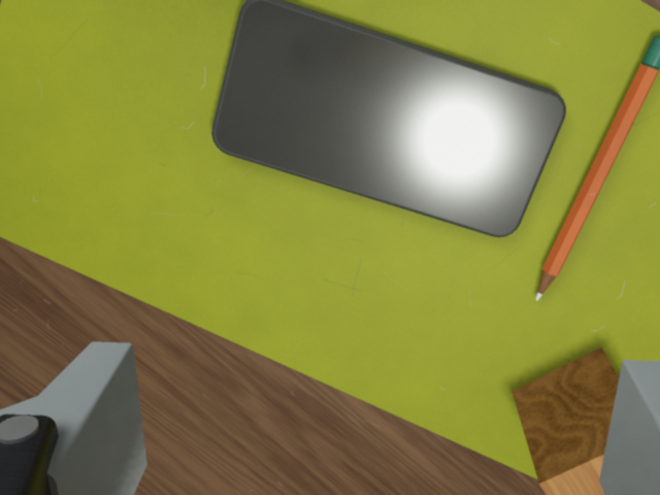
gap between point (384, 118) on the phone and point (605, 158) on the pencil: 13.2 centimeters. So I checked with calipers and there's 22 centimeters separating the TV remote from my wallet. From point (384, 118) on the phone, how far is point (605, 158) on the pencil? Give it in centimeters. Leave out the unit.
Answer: 13.2
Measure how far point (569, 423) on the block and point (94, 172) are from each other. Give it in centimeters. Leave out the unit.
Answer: 32.7
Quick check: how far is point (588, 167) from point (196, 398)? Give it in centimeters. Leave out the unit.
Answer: 30.3
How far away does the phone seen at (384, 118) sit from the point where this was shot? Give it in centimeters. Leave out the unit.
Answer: 41.6
